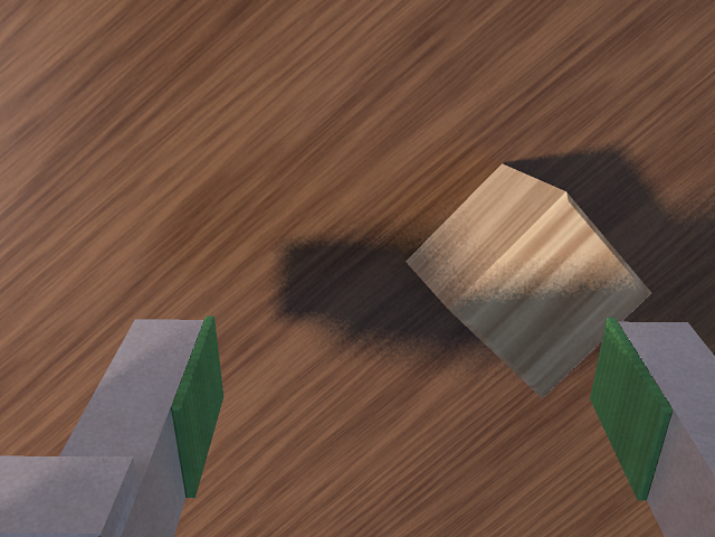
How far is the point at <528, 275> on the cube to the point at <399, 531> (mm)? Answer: 103
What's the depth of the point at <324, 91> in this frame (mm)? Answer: 157
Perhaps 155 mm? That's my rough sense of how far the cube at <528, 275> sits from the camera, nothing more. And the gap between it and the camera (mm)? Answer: 144
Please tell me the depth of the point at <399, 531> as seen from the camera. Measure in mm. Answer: 205
